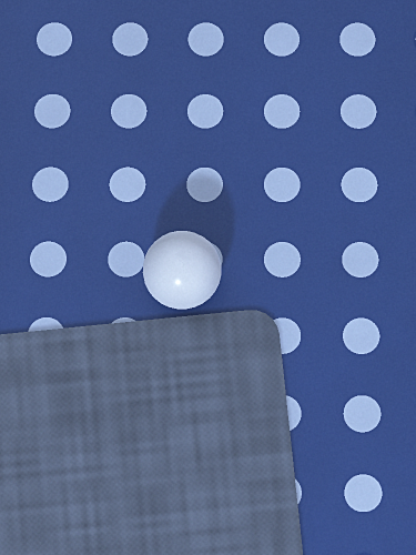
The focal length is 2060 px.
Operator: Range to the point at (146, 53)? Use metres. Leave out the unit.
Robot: 0.689
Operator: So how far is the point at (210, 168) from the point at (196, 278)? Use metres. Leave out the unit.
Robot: 0.049
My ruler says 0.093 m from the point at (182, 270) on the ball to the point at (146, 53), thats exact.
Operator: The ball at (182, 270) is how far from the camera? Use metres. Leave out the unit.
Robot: 0.698
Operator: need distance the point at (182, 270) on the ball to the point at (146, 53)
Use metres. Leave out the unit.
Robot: 0.093
